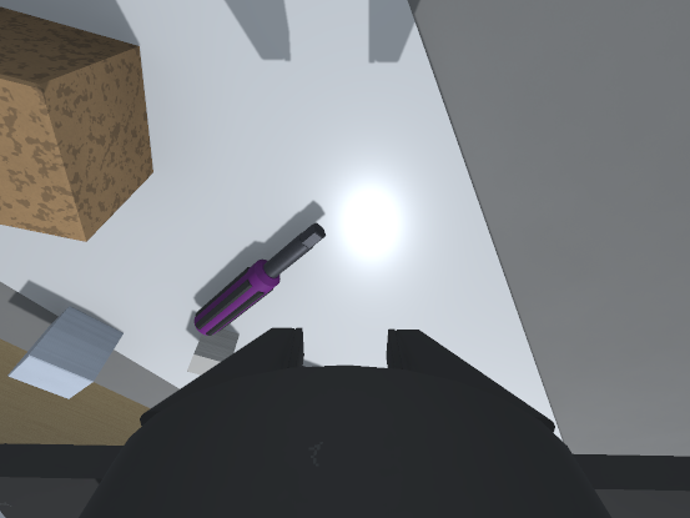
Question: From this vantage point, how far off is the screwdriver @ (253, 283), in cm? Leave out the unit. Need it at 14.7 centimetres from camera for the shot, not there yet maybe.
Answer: 18.4

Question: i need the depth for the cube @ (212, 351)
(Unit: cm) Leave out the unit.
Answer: 22.6

